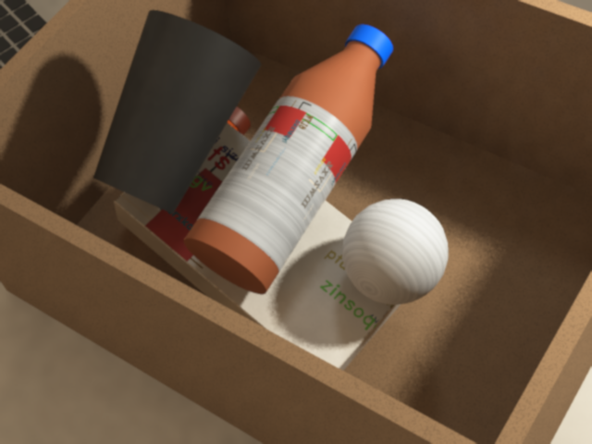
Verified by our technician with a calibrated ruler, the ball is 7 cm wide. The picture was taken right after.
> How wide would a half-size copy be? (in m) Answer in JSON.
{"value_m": 0.035}
